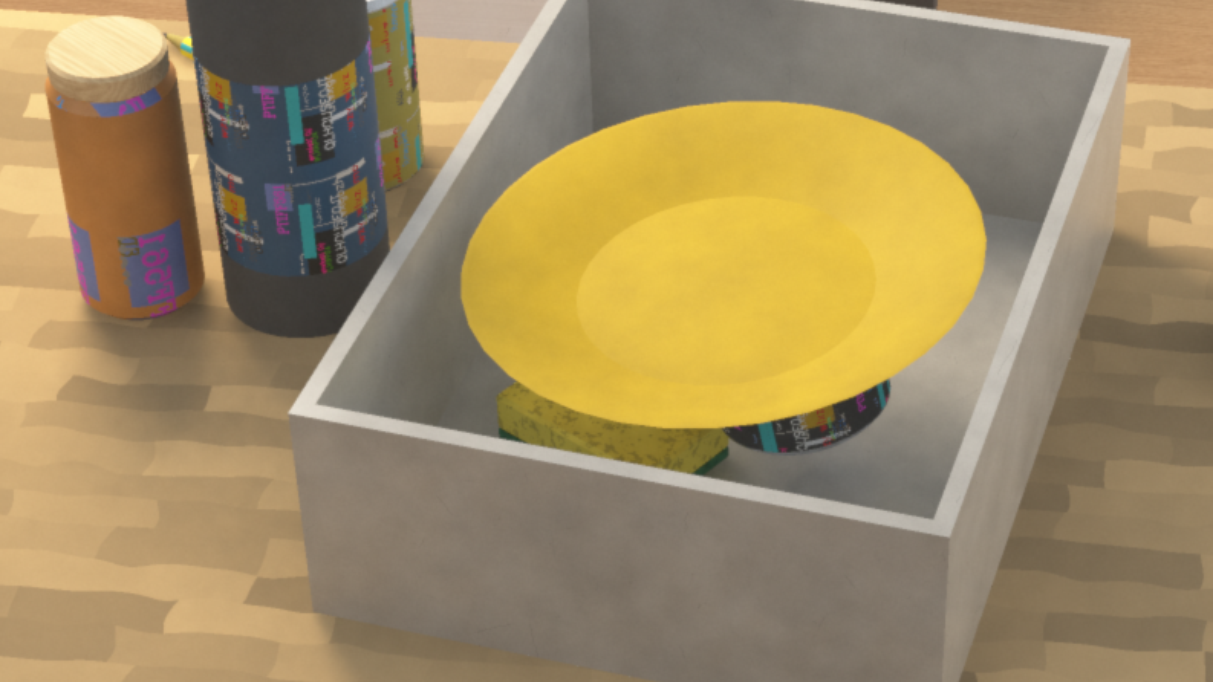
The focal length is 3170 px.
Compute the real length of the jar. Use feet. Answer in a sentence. It comes to about 0.5 ft.
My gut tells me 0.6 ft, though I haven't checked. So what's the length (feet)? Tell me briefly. 0.5 ft end to end.
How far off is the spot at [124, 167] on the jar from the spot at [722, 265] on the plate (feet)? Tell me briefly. Around 1 ft.
